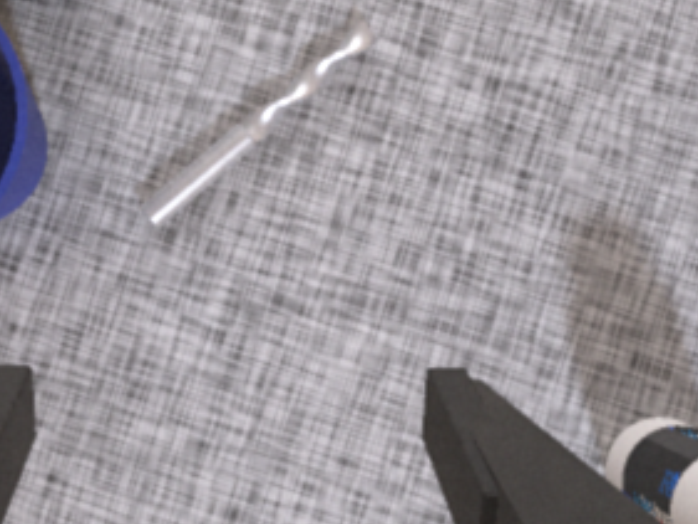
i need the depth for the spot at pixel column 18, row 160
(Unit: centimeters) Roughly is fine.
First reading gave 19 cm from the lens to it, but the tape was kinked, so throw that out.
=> approximately 26 cm
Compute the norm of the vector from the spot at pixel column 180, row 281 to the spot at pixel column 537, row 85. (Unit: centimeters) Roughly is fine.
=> approximately 16 cm
